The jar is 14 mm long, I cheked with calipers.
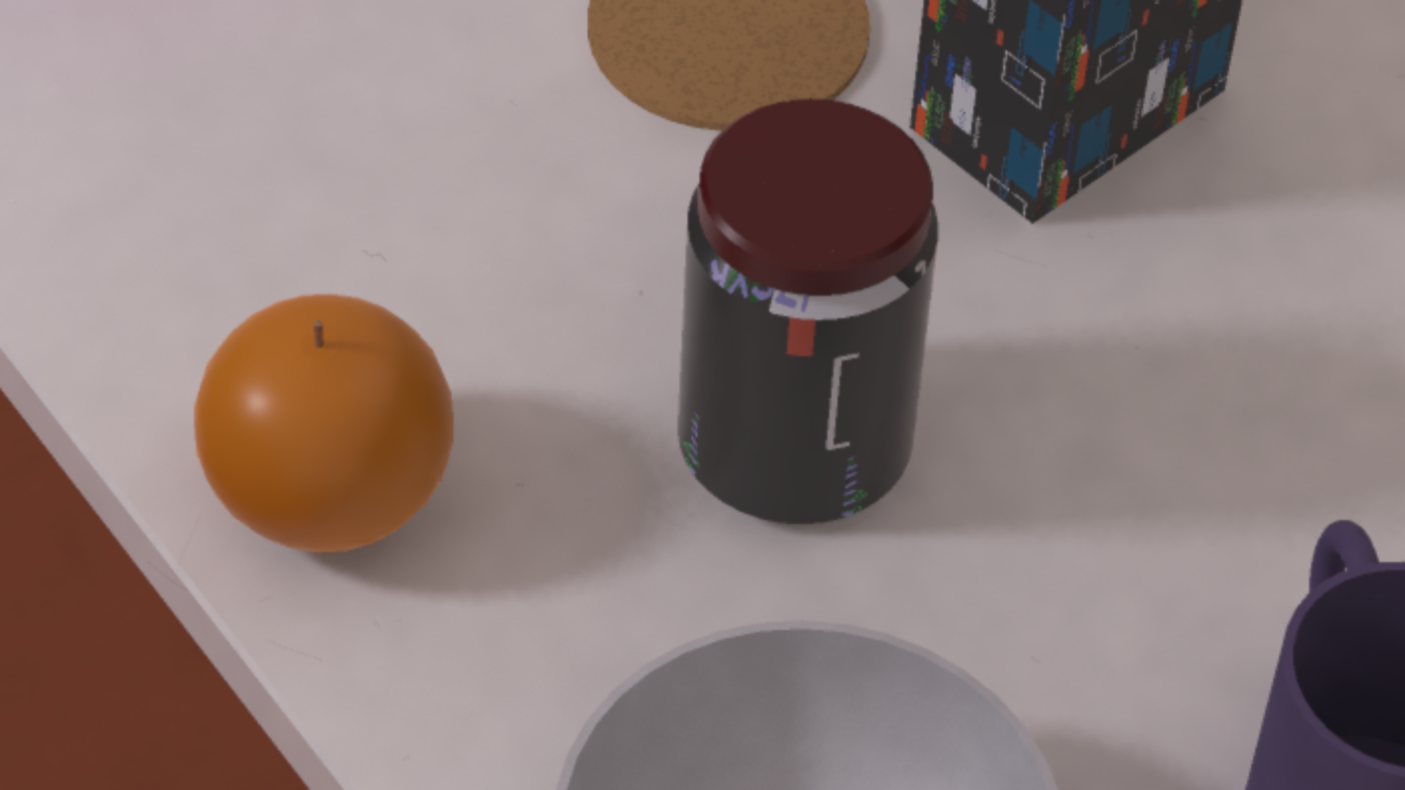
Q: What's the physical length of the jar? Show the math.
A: 14 mm can't be right, so I'll go by the picture.
Distance ≈ 117.1 cm
Edge pixels: (790, 523), (822, 100)
Span in the image = √((822 − 790)² + (523 − 100)²) = 424 px
Focal length ≈ 3840 px
Physical span = distance × span in the image / focal length = 117.1 × 424 / 3840 = 12.9 cm
